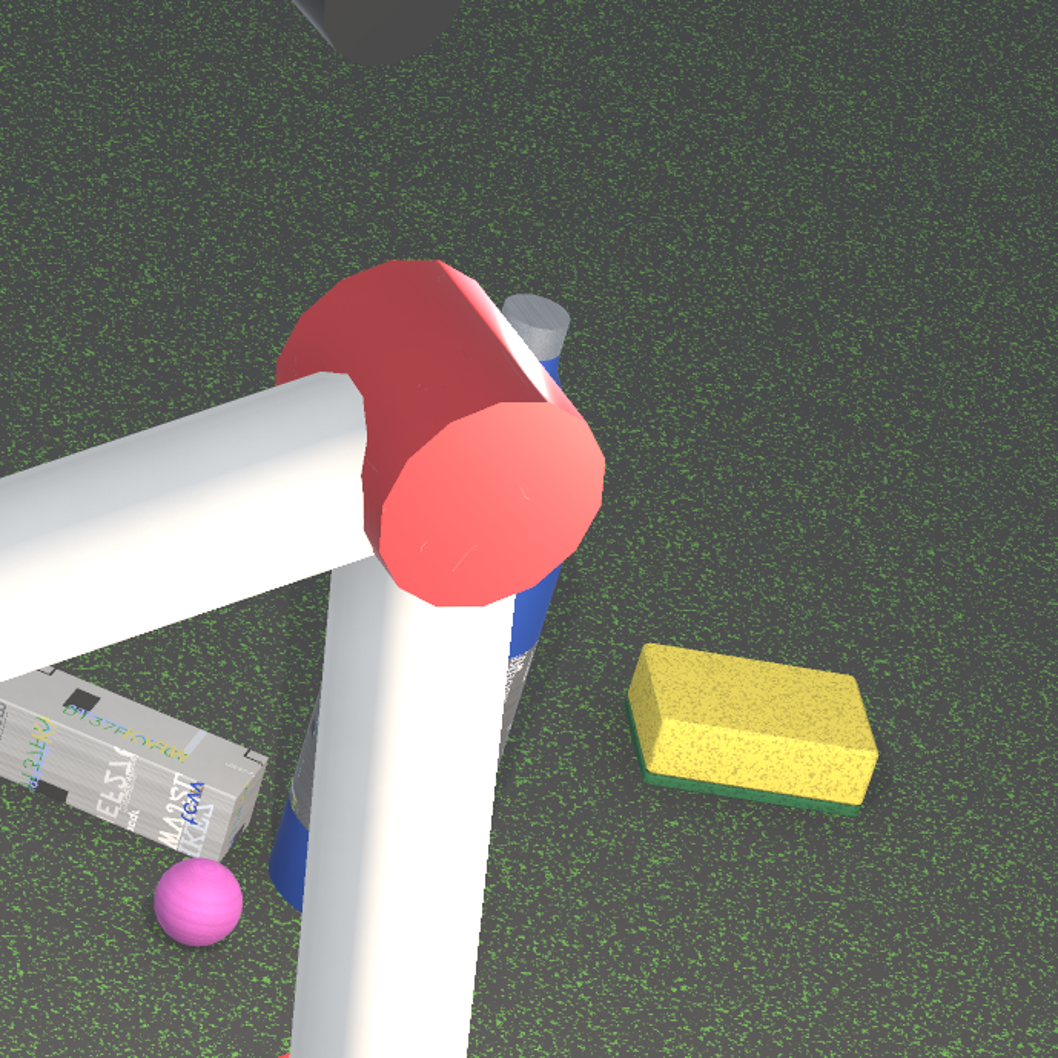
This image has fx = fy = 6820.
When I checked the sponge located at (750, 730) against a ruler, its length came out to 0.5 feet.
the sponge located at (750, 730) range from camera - 13.2 feet.
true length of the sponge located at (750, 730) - 0.5 feet.
